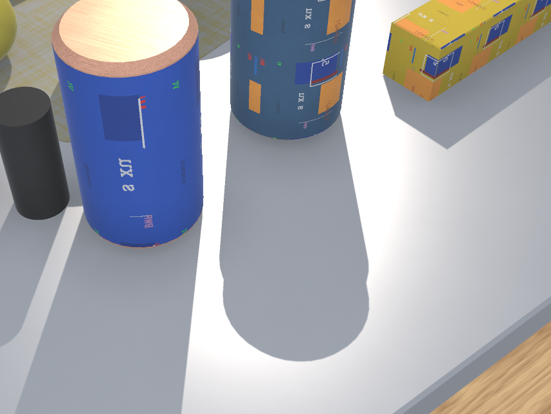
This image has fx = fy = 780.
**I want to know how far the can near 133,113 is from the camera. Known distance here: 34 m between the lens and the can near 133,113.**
I think there's been a mix-up: it looks like 34 centimeters, not 34 m.

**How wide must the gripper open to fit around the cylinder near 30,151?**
Roughly 3 centimeters.

